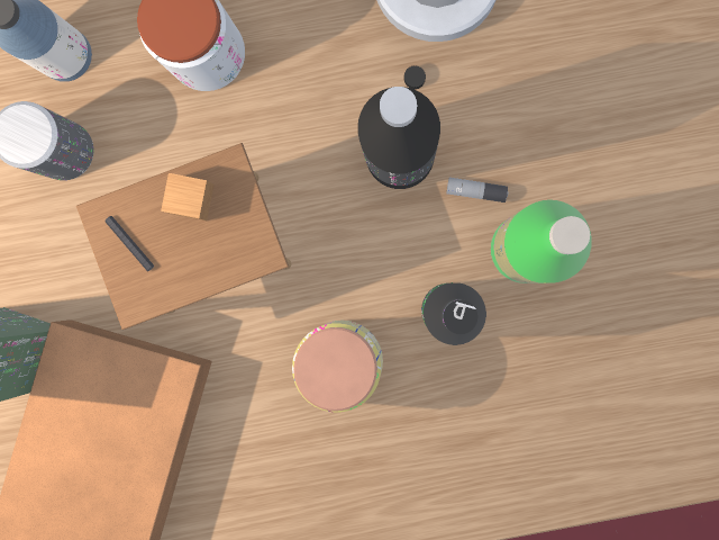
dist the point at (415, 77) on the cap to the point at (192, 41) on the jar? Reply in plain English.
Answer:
That's roughly 25 cm.
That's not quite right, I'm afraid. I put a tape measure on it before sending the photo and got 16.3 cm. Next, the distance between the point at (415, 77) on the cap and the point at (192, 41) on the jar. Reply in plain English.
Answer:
Straight line: 16.3 cm.
